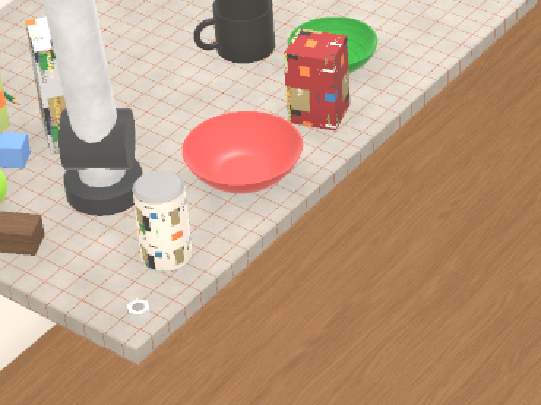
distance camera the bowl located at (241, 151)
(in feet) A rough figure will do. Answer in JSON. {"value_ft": 8}
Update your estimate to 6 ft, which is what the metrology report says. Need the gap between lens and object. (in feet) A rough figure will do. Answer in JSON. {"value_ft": 6}
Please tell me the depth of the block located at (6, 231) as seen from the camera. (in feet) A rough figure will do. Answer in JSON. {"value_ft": 6}
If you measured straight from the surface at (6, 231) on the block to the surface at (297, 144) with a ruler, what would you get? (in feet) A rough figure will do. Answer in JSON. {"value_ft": 1}
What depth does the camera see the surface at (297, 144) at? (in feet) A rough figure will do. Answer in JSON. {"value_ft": 6}
